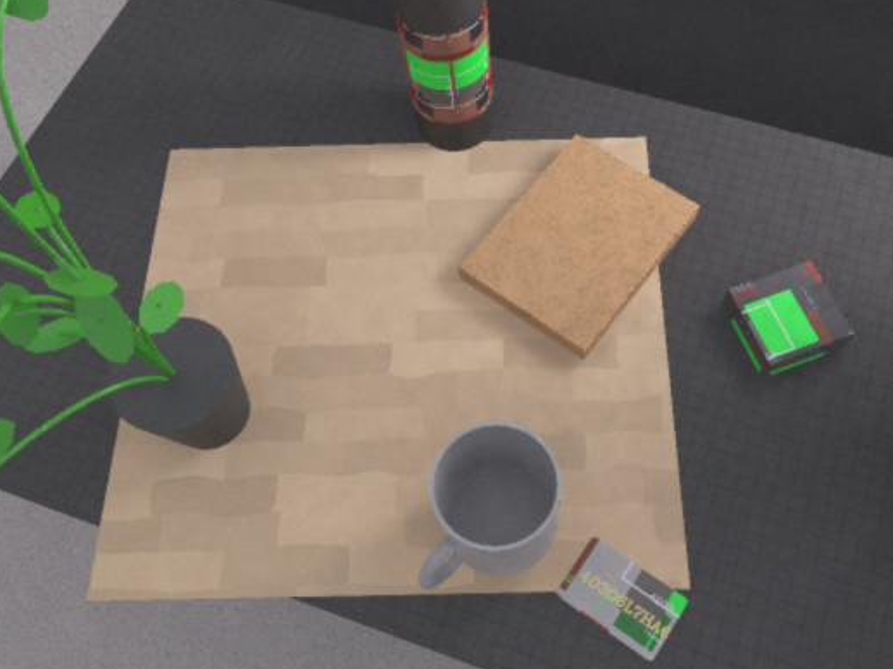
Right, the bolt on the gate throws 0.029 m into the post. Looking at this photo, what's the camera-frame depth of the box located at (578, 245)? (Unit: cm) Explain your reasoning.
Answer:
Real span ≈ 13.9 cm
Edge pixels: (521, 195), (639, 288)
Apparent span = √((639 − 521)² + (288 − 195)²) = 150 px
Focal length ≈ 850 px
Distance from the camera = focal length × real span / apparent span = 850 × 13.9 / 150 = 78.8 cm
